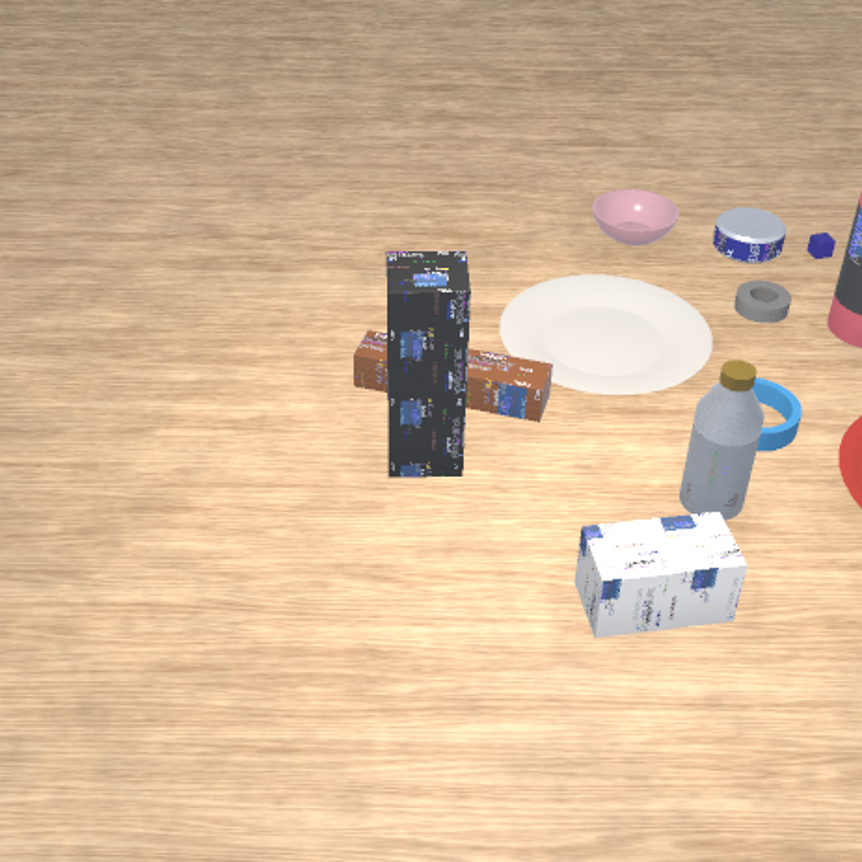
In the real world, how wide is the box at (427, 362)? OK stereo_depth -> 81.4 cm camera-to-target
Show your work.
Depth ~ 81.4 cm (as stated)
Edge pixels: (388, 363), (466, 363)
Size in pixels = 466 - 388 = 78 px
Focal length ~ 1240 px
Actual size = depth * size in pixels / focal length = 81.4 * 78 / 1240 = 5.1 cm
